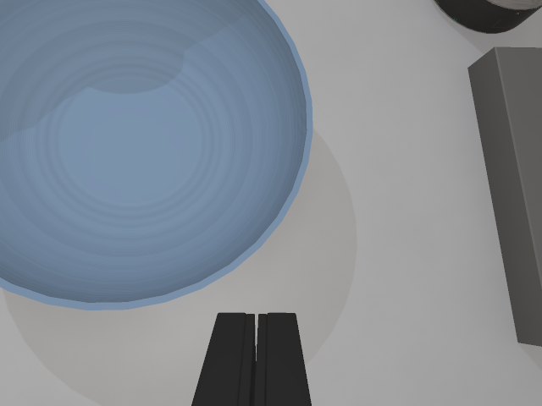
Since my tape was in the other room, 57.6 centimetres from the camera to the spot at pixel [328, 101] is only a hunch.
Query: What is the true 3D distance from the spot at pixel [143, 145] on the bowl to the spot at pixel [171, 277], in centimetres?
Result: About 7.7 centimetres.
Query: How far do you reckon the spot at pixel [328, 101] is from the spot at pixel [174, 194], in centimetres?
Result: About 10.9 centimetres.
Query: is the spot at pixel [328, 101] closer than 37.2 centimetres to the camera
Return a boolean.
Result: True
